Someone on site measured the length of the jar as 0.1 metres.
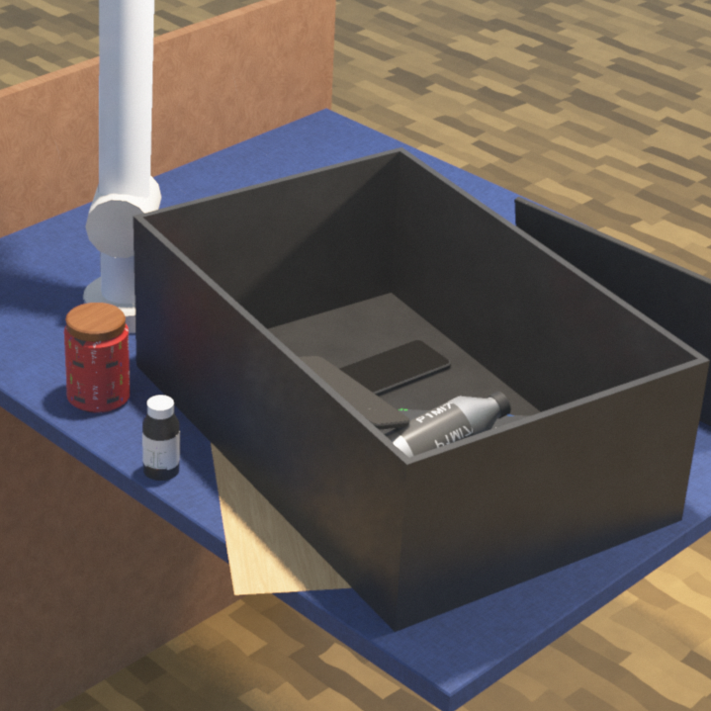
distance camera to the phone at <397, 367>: 1.77 metres.
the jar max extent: 0.1 metres.
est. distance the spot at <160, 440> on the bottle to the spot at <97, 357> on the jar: 0.12 metres.
